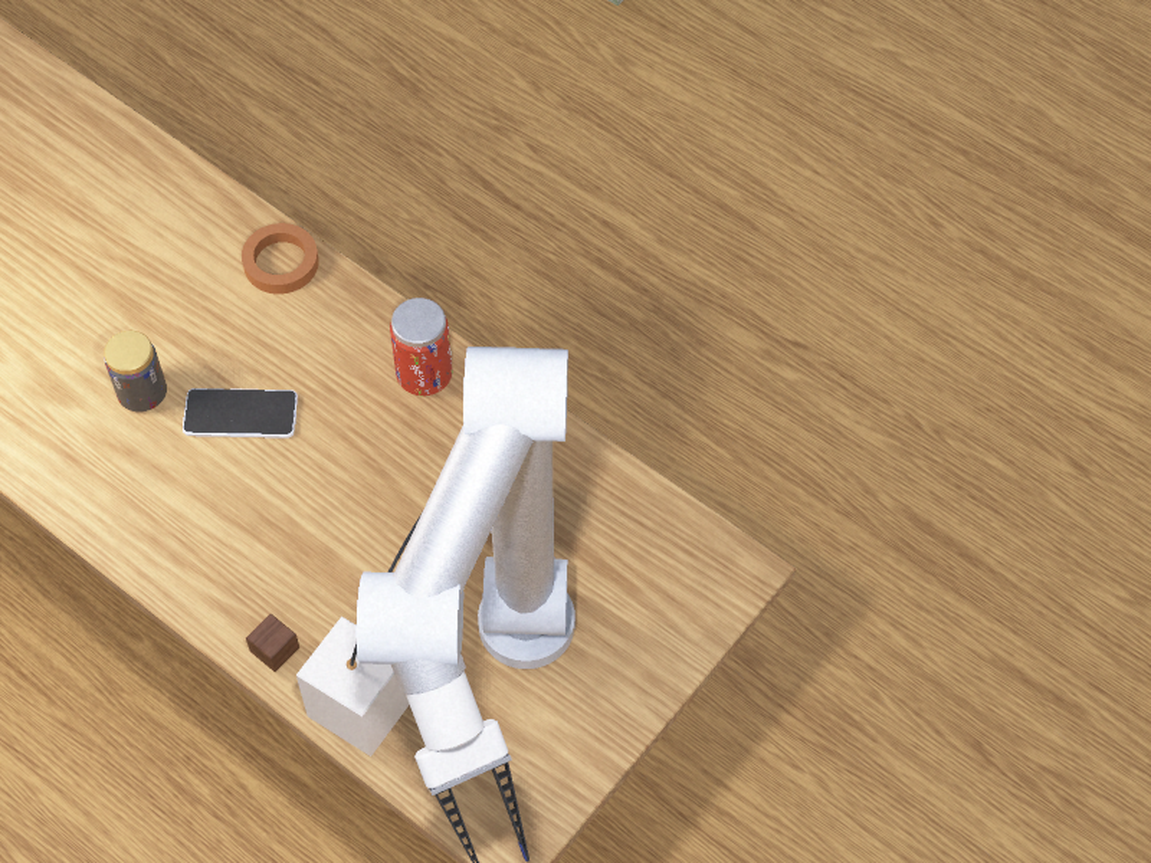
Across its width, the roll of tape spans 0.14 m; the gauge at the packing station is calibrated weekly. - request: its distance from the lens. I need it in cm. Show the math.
True size ≈ 14.0 cm (given)
Opposite edges: (242, 258), (317, 258)
Size in pixels = 317 - 242 = 75 px
Focal length ≈ 2050 px
Depth = focal length * true size / size in pixels = 2050 * 14.0 / 75 = 382.7 cm
